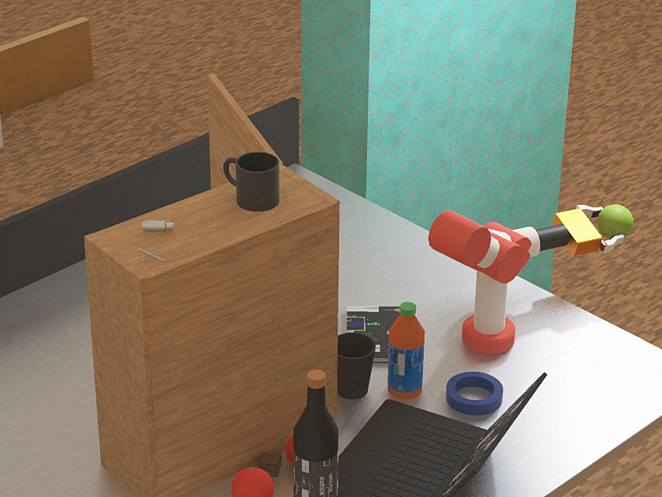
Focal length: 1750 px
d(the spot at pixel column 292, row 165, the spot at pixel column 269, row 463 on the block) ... 3.8 ft
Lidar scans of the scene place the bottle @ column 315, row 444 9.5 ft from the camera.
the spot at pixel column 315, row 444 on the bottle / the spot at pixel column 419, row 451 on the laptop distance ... 1.1 ft
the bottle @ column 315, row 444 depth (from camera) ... 9.5 ft
